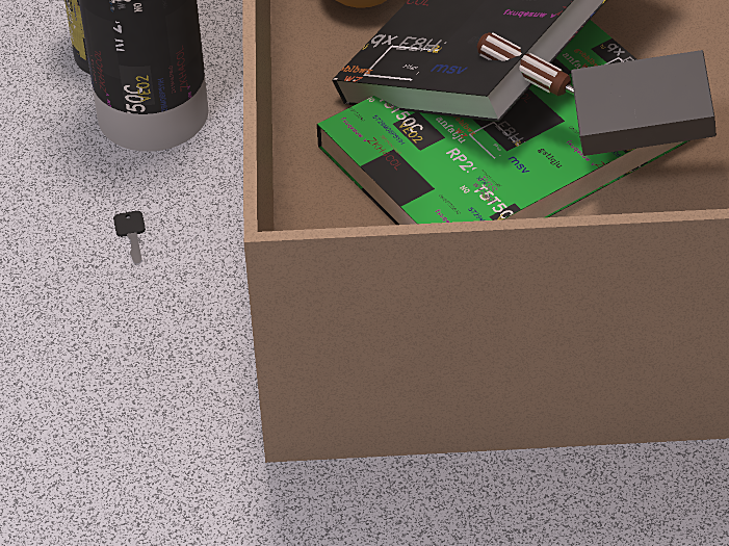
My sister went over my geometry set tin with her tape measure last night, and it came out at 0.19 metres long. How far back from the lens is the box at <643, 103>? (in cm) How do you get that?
True size ≈ 9.8 cm
Opposite edges: (576, 113), (710, 93)
Size in the image = sqrt((710 - 576)^2 + (113 - 93)^2) = 135 px
Focal length ≈ 2330 px
Depth = focal length * true size / size in the image = 2330 * 9.8 / 135 = 169.1 cm
